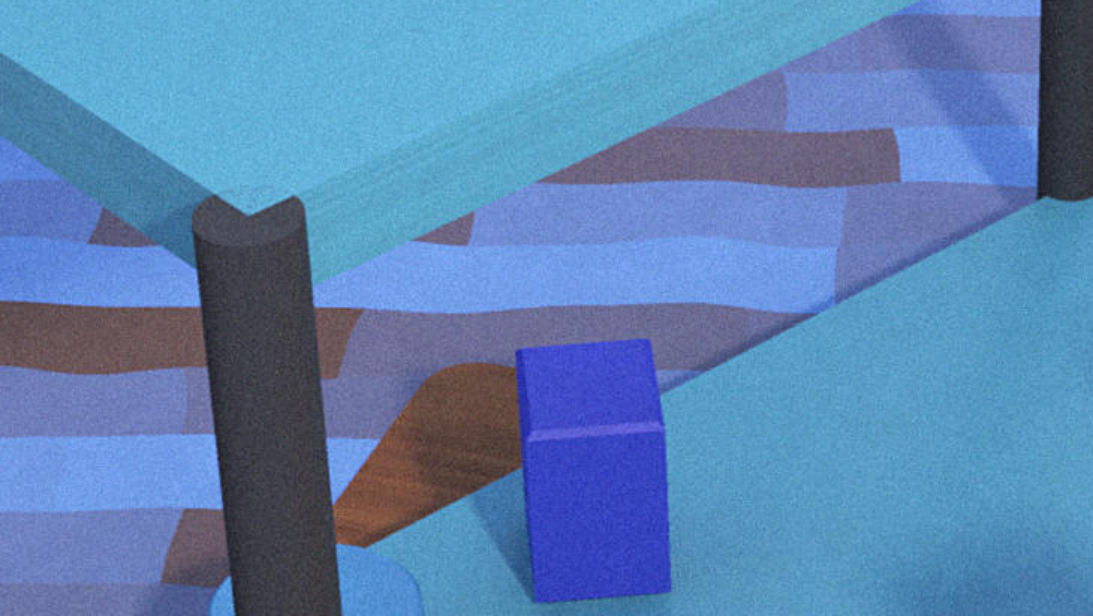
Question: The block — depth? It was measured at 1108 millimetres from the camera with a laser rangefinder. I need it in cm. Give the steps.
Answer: Distance from the camera = 110.8 cm, as given
So the depth is 110.8 cm.
